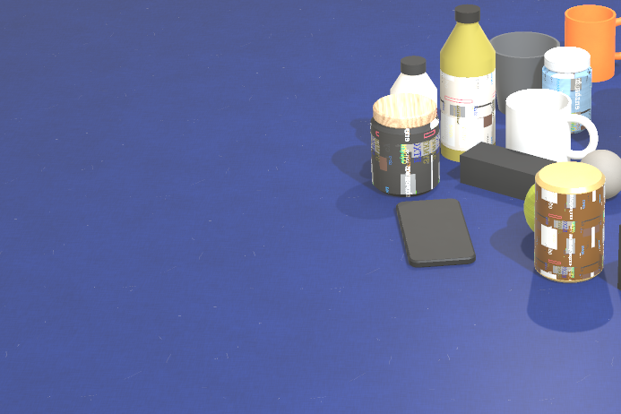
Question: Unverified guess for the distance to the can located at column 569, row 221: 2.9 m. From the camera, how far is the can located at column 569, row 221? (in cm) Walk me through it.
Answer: Physical span ≈ 7.2 cm
Endpoints: (535, 221), (604, 222)
Apparent span = sqrt((604 - 535)^2 + (222 - 221)^2) = 69 px
Focal length ≈ 2050 px
Depth = focal length * physical span / apparent span = 2050 * 7.2 / 69 = 213.9 cm
